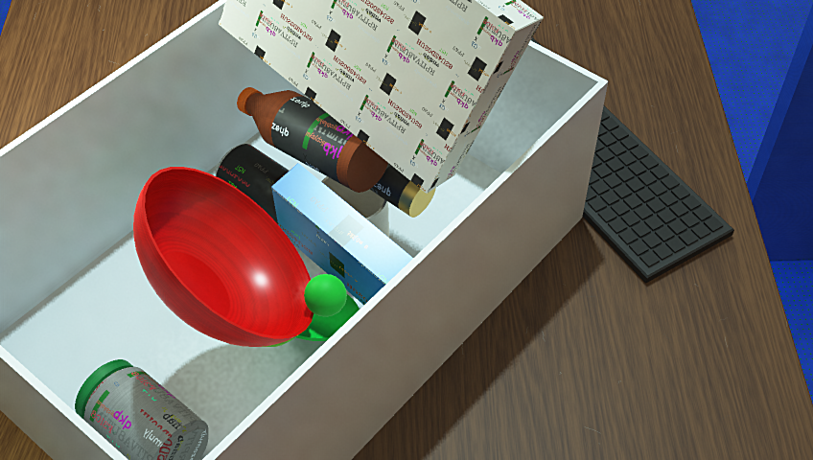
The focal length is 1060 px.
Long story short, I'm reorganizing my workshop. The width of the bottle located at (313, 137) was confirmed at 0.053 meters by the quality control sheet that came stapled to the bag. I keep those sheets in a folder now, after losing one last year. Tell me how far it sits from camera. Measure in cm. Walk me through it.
Physical span ≈ 5.3 cm (as stated)
Opposite edges: (296, 160), (324, 110)
Span in the image = sqrt((324 - 296)^2 + (160 - 110)^2) = 57 px
Depth = focal length * physical span / span in the image = 1060 * 5.3 / 57 = 98.6 cm
